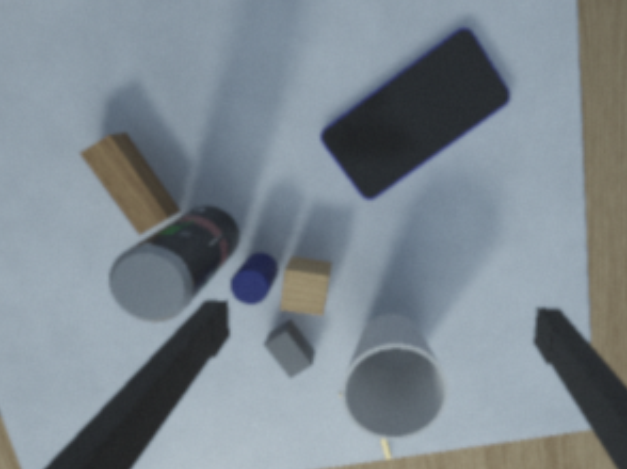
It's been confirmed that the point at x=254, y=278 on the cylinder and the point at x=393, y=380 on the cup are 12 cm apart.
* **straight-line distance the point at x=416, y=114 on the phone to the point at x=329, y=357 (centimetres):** 17.7
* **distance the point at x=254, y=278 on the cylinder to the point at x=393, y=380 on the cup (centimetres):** 12
